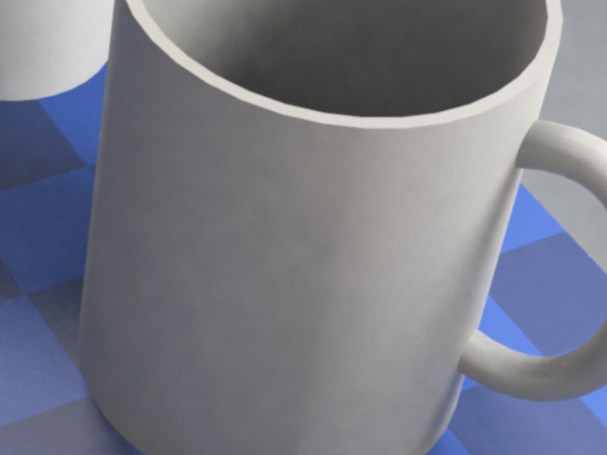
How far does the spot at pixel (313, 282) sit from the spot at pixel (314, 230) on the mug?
0.014 meters.
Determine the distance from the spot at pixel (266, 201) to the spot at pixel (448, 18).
0.084 meters.
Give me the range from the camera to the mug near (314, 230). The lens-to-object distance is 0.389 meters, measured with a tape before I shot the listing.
0.389 meters.
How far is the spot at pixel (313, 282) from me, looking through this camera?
0.398 meters.
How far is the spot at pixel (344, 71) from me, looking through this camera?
0.466 meters.
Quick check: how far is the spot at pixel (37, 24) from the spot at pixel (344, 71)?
0.08 meters.
